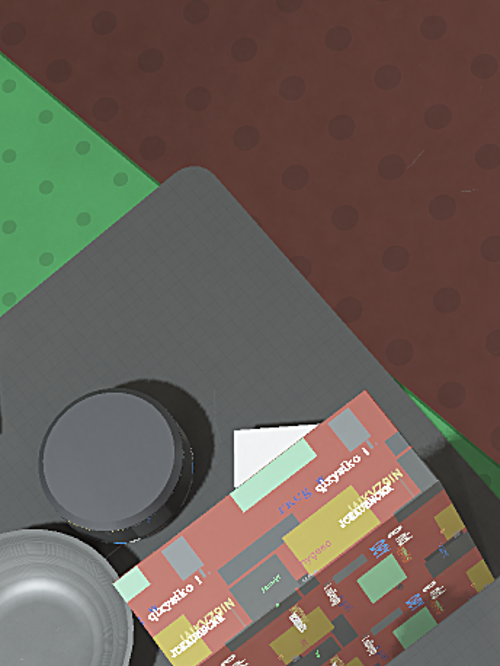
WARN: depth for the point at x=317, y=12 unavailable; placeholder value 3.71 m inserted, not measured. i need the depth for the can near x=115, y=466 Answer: around 1.89 m
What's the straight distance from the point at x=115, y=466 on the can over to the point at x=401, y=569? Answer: around 0.22 m
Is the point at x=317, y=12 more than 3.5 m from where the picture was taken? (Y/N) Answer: N
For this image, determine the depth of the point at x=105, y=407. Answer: around 1.91 m
